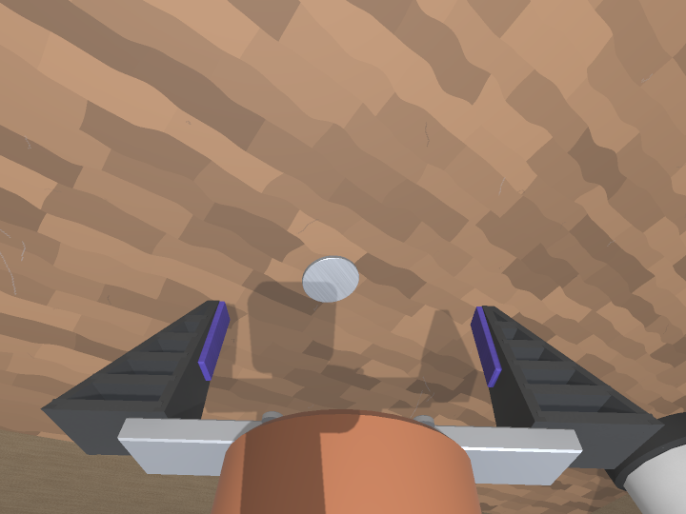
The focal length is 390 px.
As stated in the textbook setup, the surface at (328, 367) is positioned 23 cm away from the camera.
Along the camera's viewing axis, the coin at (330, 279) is 19 cm out.
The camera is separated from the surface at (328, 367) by 23 cm.
